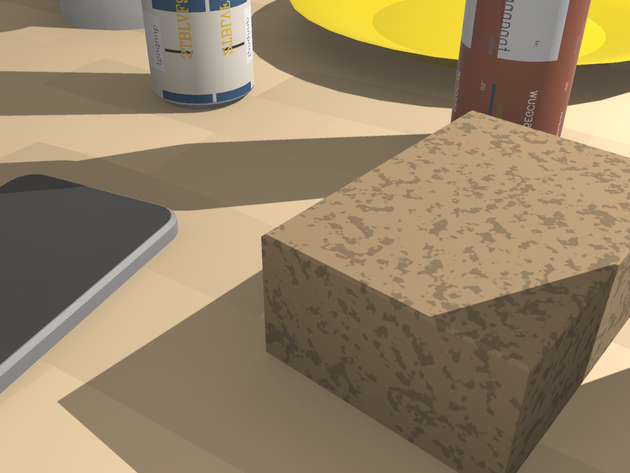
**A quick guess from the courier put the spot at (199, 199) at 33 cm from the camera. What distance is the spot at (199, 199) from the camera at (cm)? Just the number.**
27.4

